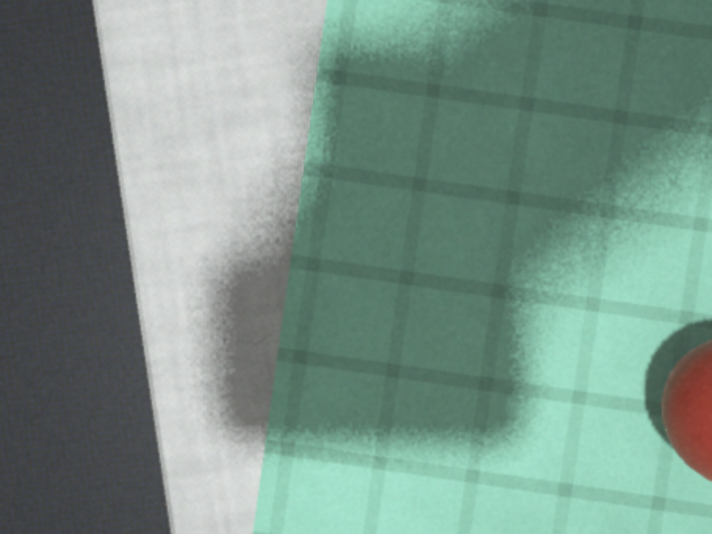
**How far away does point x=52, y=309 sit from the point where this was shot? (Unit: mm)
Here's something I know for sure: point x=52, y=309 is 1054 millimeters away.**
1054 millimeters

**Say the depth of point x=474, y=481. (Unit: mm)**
about 260 millimeters

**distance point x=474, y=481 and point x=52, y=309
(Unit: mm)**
about 891 millimeters

